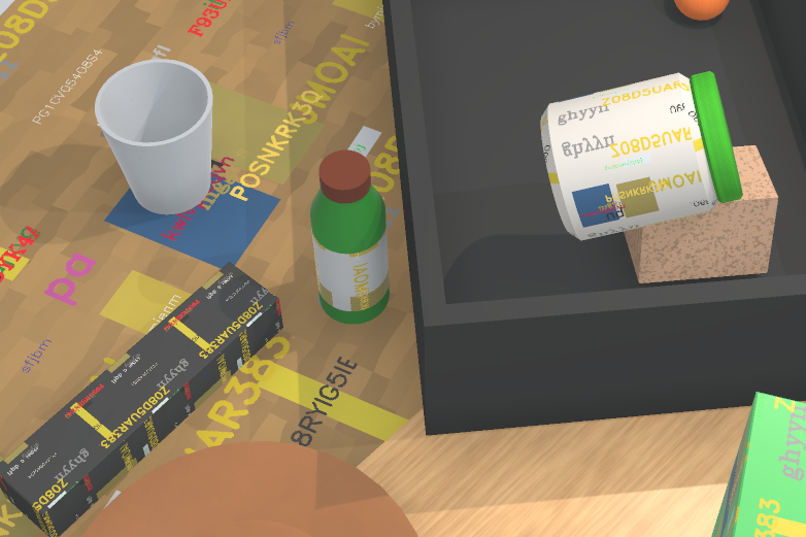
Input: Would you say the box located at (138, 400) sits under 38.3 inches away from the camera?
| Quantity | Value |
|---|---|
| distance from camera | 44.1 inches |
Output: No
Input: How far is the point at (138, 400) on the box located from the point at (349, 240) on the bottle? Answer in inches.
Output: Straight line: 7.8 inches.
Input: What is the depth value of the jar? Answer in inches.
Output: That's 42.9 inches.
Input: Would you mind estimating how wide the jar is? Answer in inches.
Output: 5.3 inches
